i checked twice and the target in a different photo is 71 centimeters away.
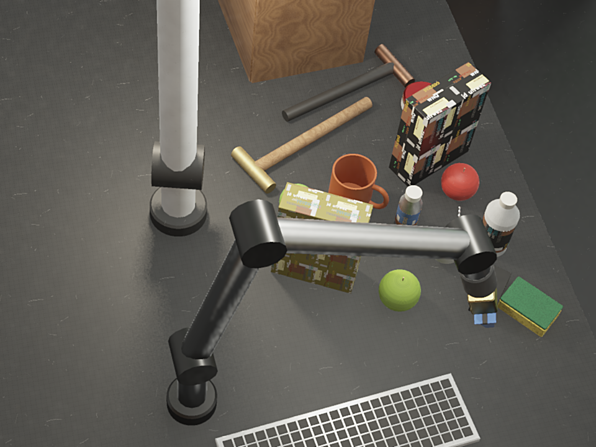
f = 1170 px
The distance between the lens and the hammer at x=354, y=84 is 242 centimeters.
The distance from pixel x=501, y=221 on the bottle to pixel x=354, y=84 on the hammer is 47 centimeters.
